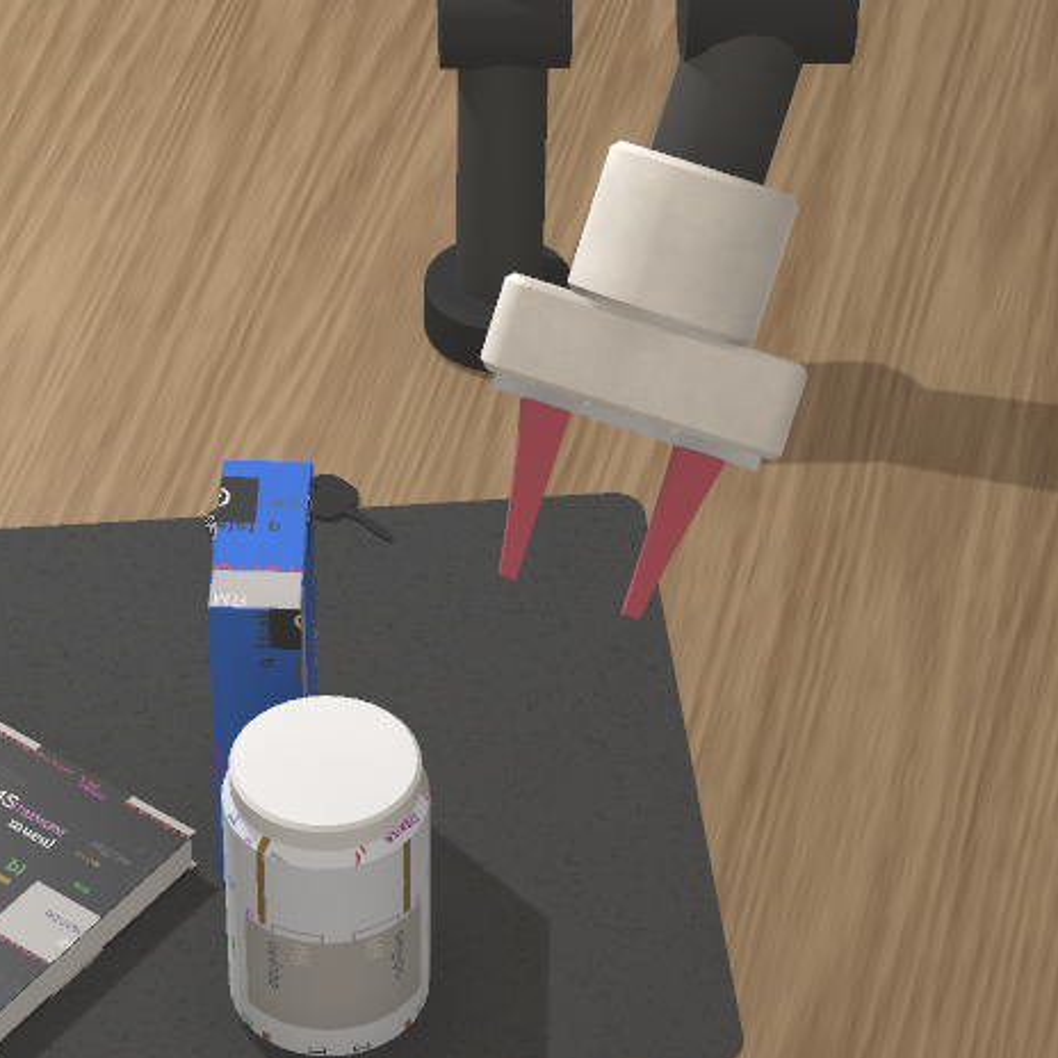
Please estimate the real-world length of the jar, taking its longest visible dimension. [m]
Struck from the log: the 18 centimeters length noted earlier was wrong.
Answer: It measures roughly 0.16 metres.
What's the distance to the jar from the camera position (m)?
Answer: I'd say 1.84 metres.
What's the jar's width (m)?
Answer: It's about 0.08 metres across.
